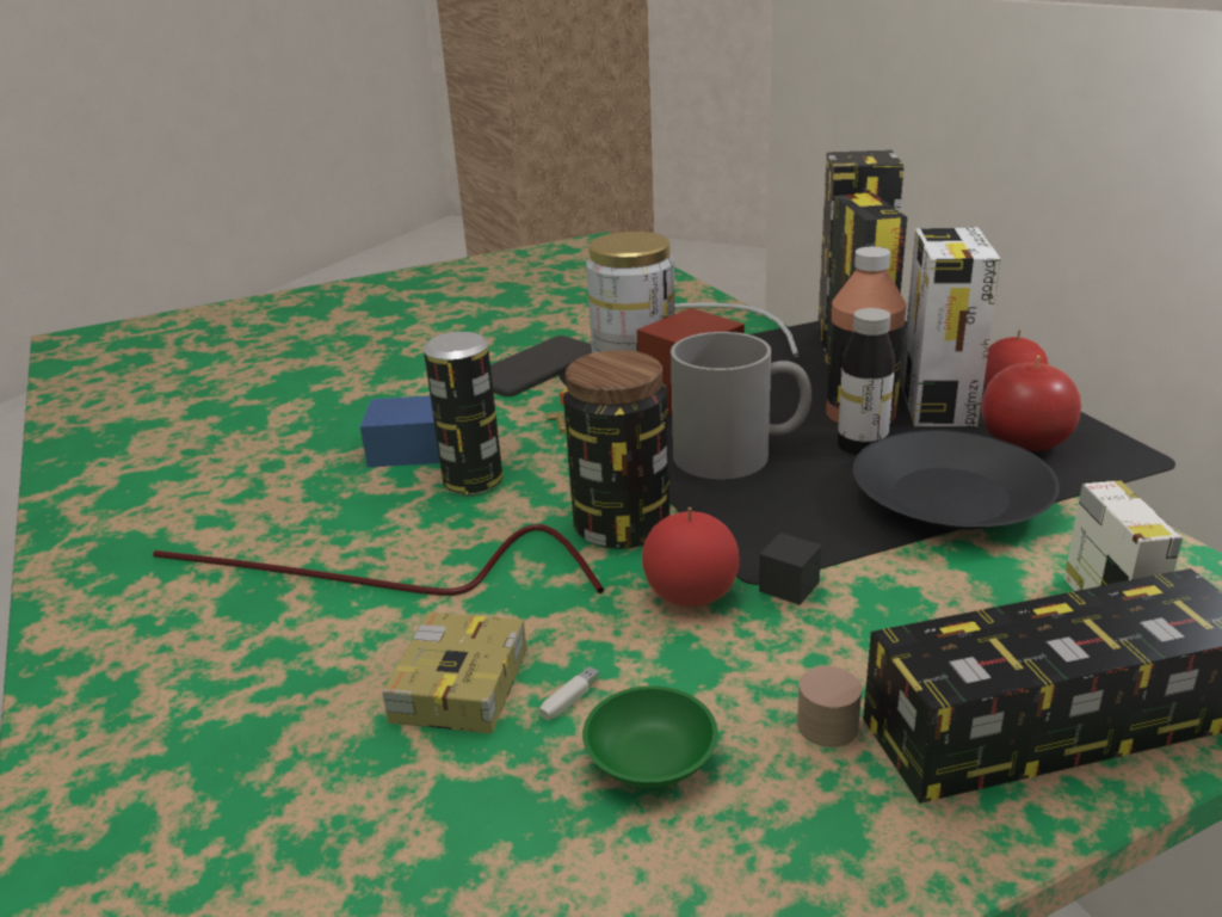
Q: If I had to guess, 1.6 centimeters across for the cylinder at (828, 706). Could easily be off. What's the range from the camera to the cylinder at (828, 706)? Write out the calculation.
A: True span: about 3.4 cm
Opposite edges: (799, 705), (859, 708)
Apparent span = sqrt((859 - 799)^2 + (708 - 705)^2) = 60 px
Focal length: about 1010 px
Distance from the camera = focal length * true span / apparent span = 1010 * 3.4 / 60 = 57.2 cm
